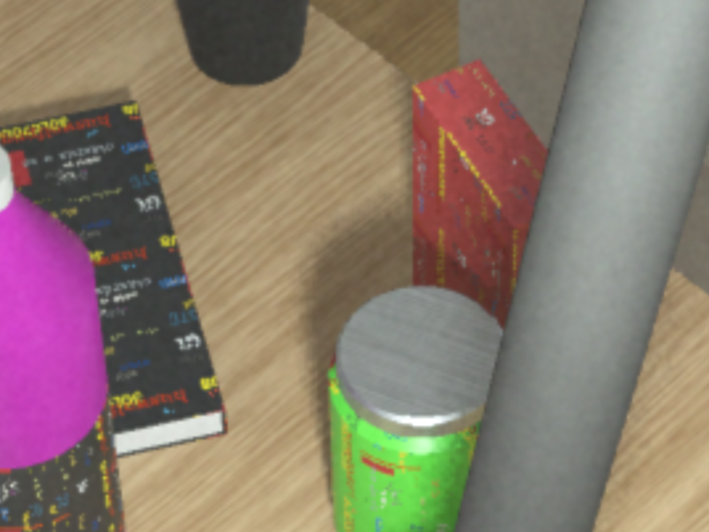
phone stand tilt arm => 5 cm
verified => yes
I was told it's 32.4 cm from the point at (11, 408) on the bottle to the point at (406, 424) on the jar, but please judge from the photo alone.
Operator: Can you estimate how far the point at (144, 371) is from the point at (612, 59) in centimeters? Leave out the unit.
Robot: 59.5
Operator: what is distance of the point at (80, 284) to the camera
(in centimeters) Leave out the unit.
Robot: 137.1
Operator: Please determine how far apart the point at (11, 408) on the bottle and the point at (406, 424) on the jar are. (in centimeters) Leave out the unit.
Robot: 18.7
